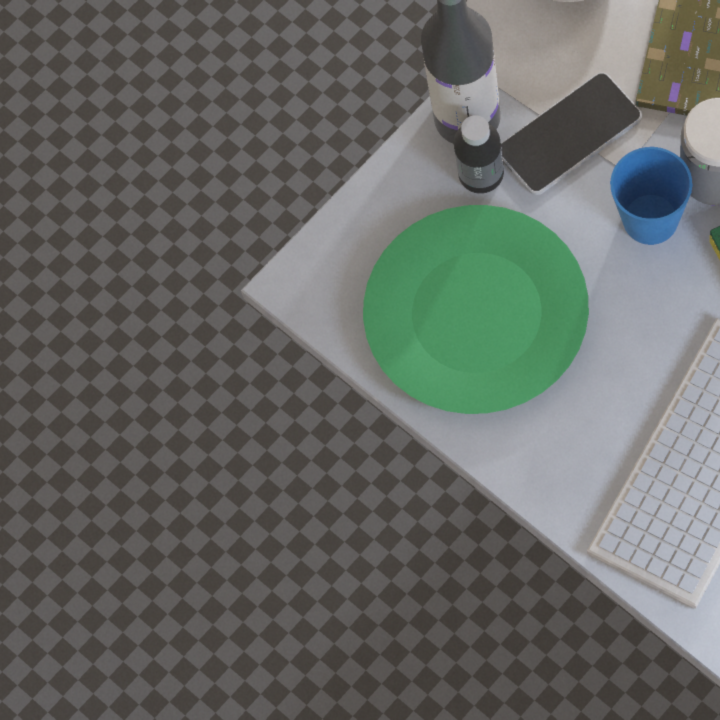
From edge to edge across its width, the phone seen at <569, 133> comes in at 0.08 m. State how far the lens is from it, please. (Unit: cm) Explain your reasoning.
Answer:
Physical size ≈ 8.0 cm (from the question)
Endpoints: (551, 107), (588, 159)
Size in pixels = √((588 - 551)² + (159 - 107)²) = 64 px
Focal length ≈ 2510 px
Depth = focal length · physical size / size in pixels = 2510 · 8.0 / 64 = 313.8 cm
